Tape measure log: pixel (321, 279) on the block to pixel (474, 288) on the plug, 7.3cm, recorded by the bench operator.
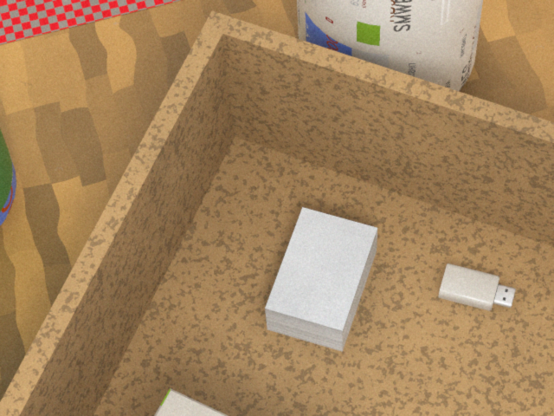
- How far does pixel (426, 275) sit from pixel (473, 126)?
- 8.9cm.
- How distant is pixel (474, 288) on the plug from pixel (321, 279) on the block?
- 7.3cm.
